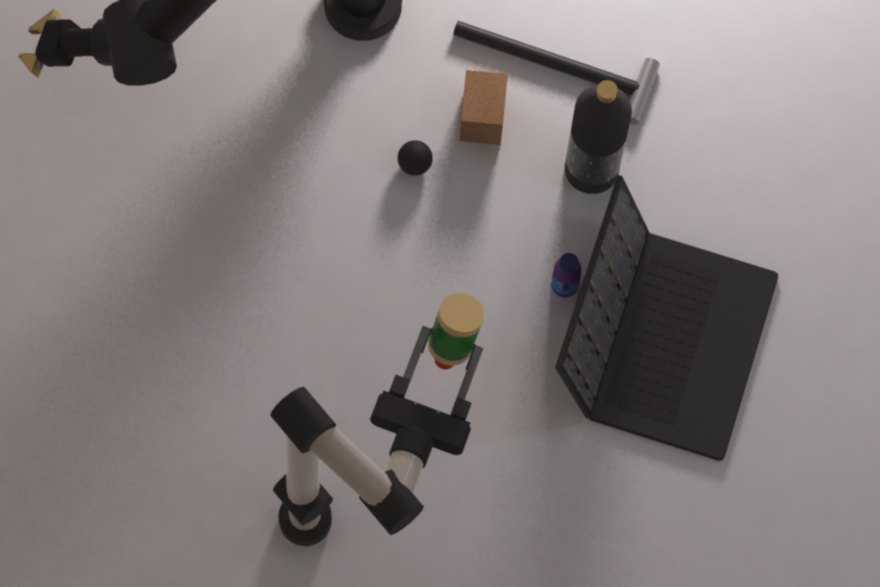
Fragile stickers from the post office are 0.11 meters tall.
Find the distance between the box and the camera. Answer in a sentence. The box is at a depth of 4.25 meters.
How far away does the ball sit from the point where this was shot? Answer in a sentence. The ball is at a depth of 4.25 meters.
